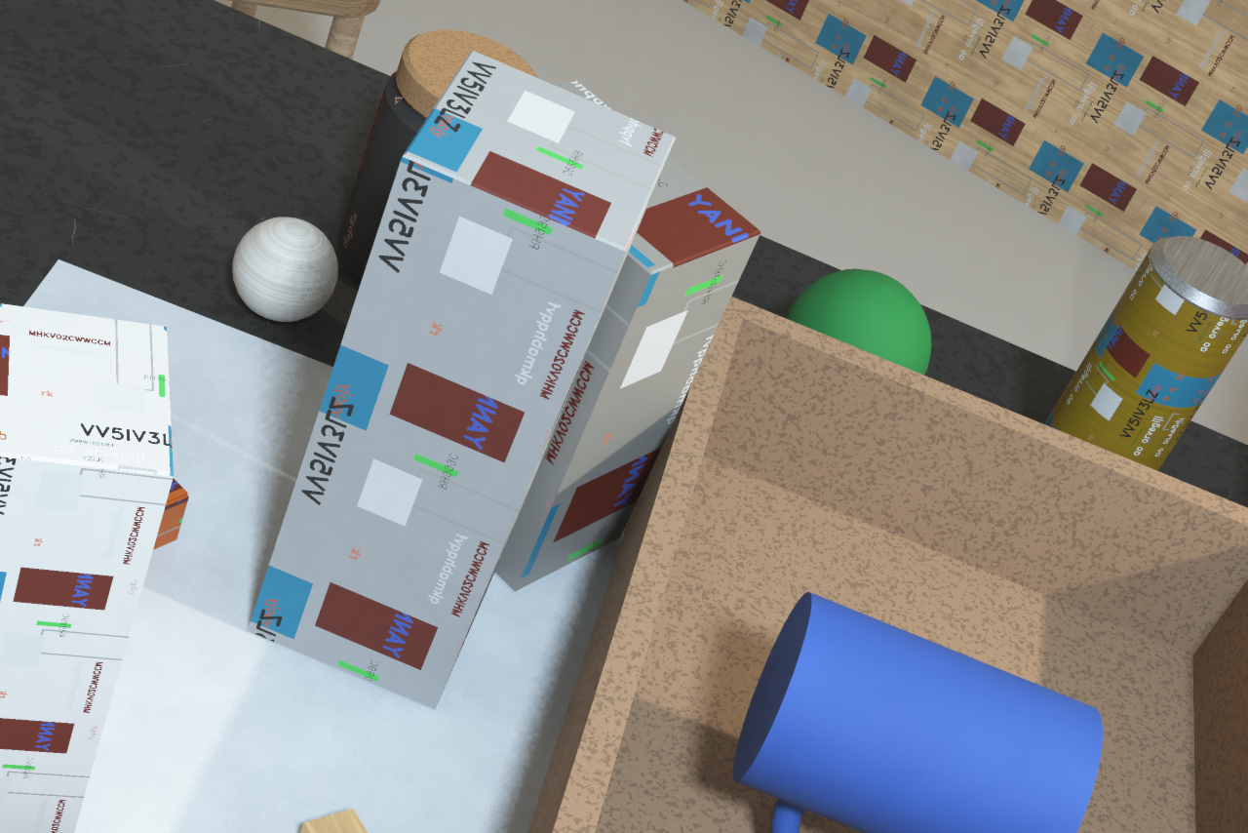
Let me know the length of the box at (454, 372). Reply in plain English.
The longest visible dimension of the box at (454, 372) is 22 cm.
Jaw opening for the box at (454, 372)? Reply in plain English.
The span of the box at (454, 372) from edge to edge is 7.2 cm.
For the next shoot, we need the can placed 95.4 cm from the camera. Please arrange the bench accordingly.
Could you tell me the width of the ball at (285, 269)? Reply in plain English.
Measured across, the ball at (285, 269) comes to 4.2 cm.
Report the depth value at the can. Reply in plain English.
The distance from the camera to the can is 91.5 cm.
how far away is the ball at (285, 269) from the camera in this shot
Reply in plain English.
The ball at (285, 269) sits 87.2 cm from the camera.
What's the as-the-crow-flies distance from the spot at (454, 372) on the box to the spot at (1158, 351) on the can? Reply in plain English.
Taking depth into account, the spot at (454, 372) on the box and the spot at (1158, 351) on the can are 36.2 cm apart.
